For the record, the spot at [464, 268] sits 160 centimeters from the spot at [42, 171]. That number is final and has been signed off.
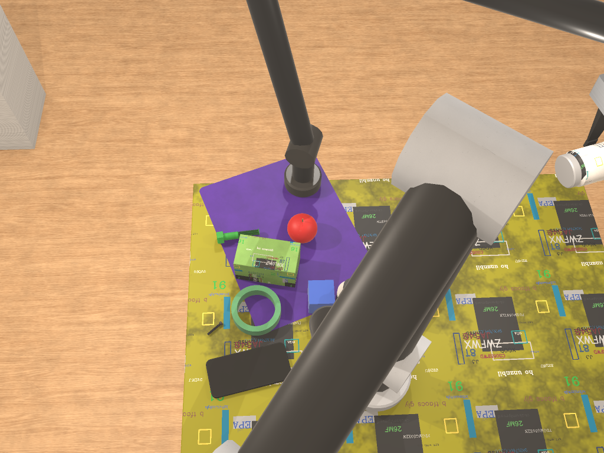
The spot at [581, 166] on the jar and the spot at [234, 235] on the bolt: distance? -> Straight line: 59.7 centimeters.
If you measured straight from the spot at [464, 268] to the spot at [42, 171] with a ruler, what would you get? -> No need to estimate: it's 160 centimeters.
